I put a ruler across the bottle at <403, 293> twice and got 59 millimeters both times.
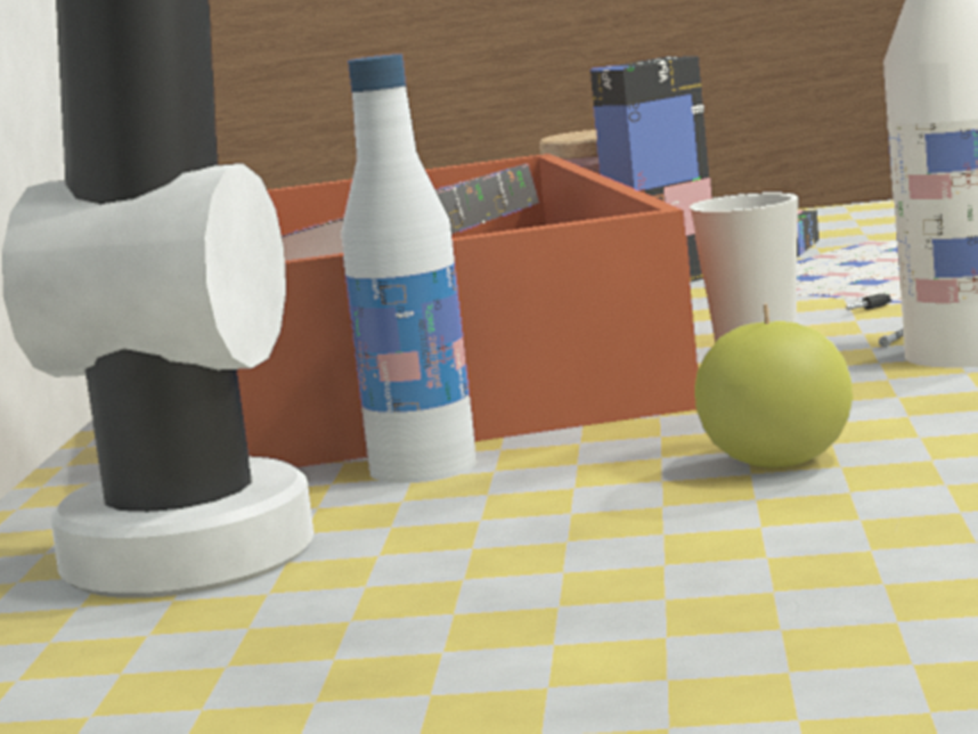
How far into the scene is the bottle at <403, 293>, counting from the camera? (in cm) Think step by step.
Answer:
Physical span ~ 5.9 cm (as stated)
Endpoints: (346, 275), (453, 262)
Span in pixels = sqrt((453 - 346)**2 + (275 - 262)**2) = 108 px
Focal length ~ 1920 px
Distance from the camera = focal length * physical span / span in pixels = 1920 * 5.9 / 108 = 104.9 cm
